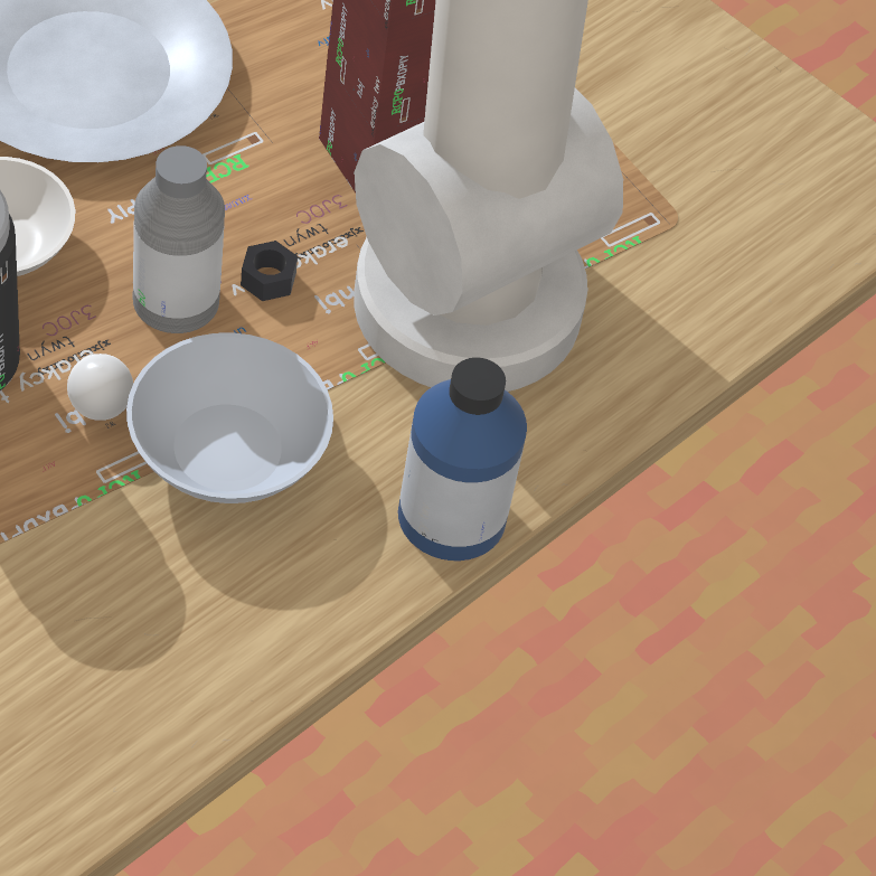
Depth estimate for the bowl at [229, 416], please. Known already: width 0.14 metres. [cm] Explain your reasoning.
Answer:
Real span ≈ 14.0 cm (from the question)
Opposite edges: (164, 350), (295, 481)
Apparent span = √((295 - 164)² + (481 - 350)²) = 185 px
Focal length ≈ 2580 px
Depth = focal length × real span / apparent span = 2580 × 14.0 / 185 = 195.2 cm
